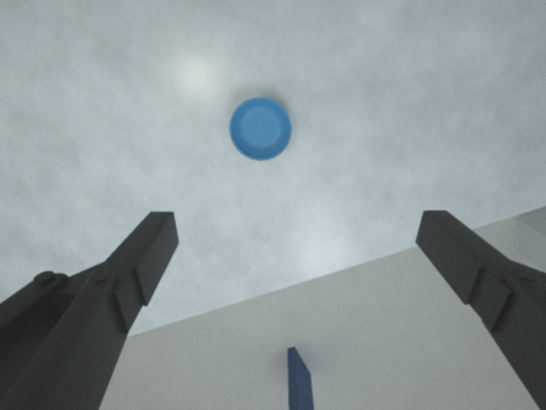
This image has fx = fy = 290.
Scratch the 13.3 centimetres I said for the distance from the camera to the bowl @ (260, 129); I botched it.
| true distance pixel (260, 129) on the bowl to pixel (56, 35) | 26.7 centimetres |
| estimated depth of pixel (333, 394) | 211.2 centimetres |
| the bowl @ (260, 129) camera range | 38.6 centimetres |
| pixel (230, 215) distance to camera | 45.1 centimetres |
